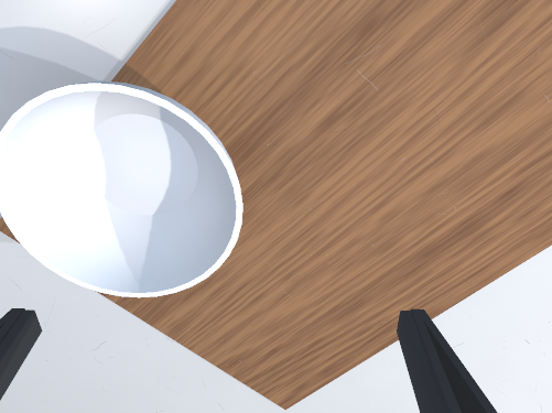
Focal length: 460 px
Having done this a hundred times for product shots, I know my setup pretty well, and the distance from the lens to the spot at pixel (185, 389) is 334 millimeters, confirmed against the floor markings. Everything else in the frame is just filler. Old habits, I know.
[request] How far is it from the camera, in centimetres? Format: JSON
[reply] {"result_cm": 33.4}
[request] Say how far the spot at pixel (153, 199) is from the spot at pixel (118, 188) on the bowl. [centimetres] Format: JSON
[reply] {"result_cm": 1.9}
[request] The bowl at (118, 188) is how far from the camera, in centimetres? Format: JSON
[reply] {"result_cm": 24}
